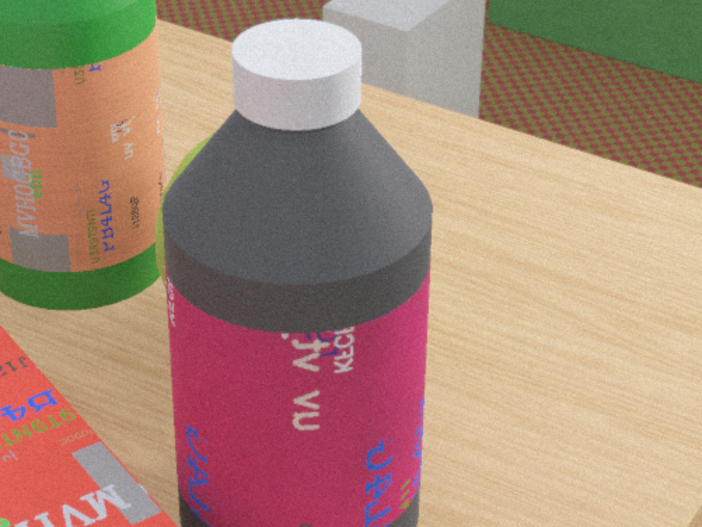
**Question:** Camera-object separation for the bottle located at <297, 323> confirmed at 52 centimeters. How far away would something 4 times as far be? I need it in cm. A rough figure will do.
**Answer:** 208

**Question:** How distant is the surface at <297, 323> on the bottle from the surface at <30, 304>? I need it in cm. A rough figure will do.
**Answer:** 22

